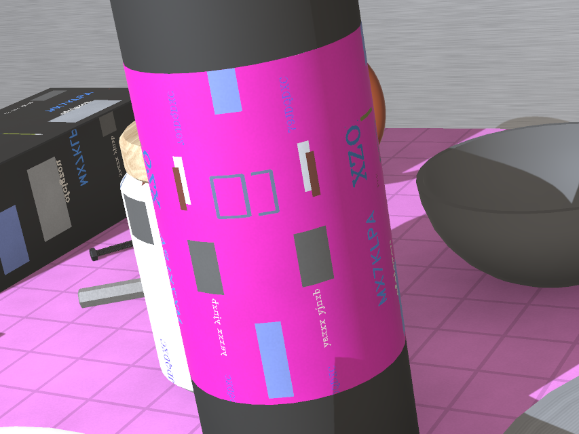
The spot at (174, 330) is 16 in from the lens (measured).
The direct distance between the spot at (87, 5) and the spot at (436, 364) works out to 23.4 in.
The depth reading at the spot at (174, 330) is 16 in.
